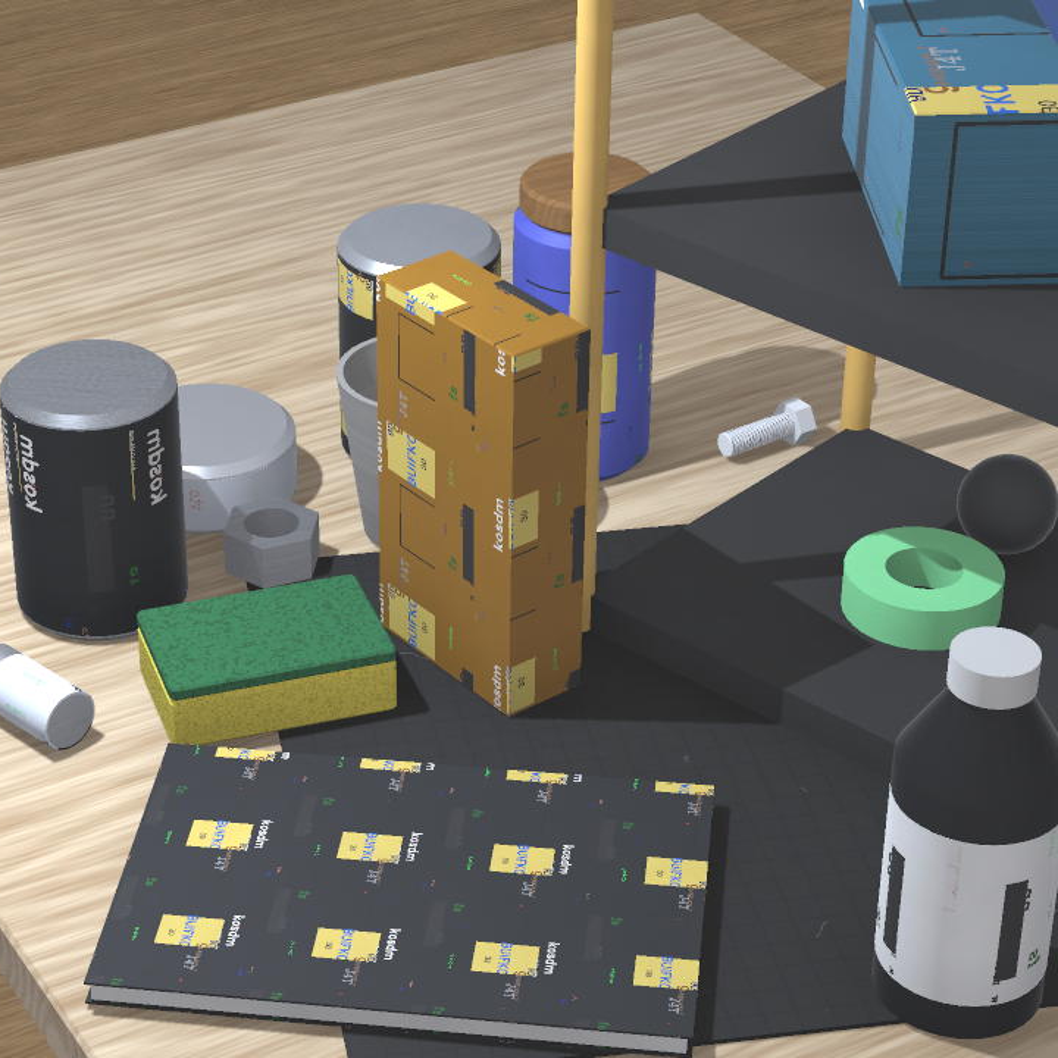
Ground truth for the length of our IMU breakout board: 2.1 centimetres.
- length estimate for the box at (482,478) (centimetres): 17.7
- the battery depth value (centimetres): 118.8
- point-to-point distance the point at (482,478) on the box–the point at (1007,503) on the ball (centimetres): 23.9
